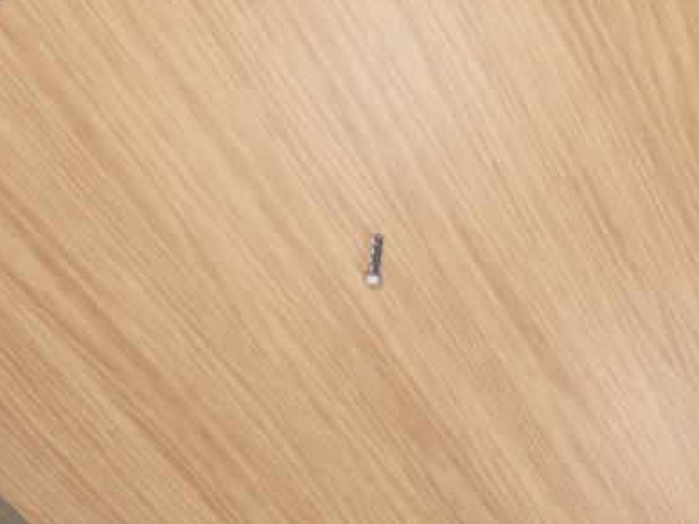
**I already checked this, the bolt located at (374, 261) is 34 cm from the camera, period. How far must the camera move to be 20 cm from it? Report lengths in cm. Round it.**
14 cm.

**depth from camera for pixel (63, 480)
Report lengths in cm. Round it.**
40 cm.

